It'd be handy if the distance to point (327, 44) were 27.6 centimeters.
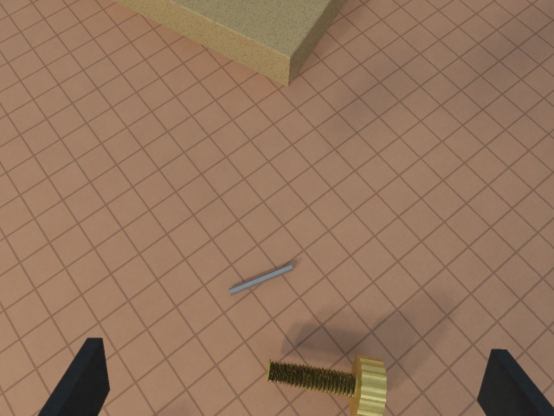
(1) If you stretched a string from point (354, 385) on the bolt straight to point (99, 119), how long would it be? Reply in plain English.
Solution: The distance from point (354, 385) on the bolt to point (99, 119) is 22.1 centimeters.
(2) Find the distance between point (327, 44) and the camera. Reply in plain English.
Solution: The range from the camera to point (327, 44) is 28.3 centimeters.
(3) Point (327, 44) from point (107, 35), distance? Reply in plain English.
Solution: The distance from point (327, 44) to point (107, 35) is 15.7 centimeters.
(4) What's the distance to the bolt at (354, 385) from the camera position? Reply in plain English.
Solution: The depth of the bolt at (354, 385) is 19.3 centimeters.
